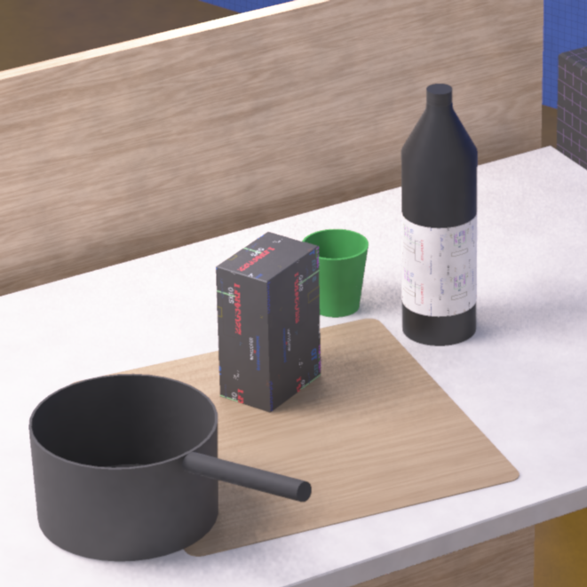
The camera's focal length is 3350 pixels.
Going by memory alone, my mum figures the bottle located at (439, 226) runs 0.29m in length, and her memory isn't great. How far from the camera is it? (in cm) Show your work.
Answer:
Physical size ~ 31.8 cm
Opposite edges: (439, 83), (439, 345)
Size in pixels = 345 - 83 = 262 px
Distance from the camera = focal length * physical size / size in pixels = 3350 * 31.8 / 262 = 406.6 cm
